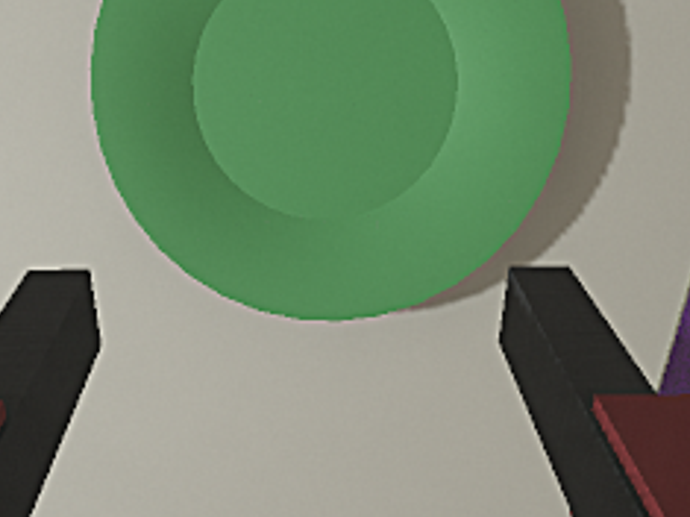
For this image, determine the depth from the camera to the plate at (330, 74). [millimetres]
318 mm
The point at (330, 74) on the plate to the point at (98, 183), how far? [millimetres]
131 mm
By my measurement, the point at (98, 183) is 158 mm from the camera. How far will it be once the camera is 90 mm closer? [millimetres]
68 mm
